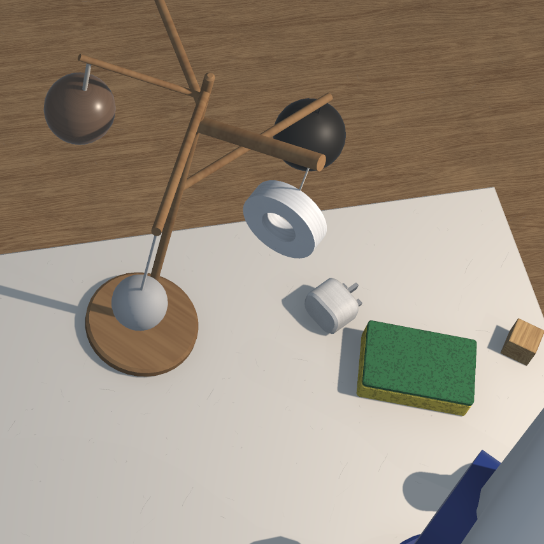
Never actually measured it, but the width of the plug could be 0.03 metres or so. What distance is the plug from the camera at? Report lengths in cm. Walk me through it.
Actual size ≈ 5.5 cm
Edge pixels: (313, 319), (357, 286)
Apparent size = sqrt((357 - 313)^2 + (319 - 286)^2) = 55 px
Focal length ≈ 1710 px
Depth = focal length * actual size / apparent size = 1710 * 5.5 / 55 = 171.0 cm
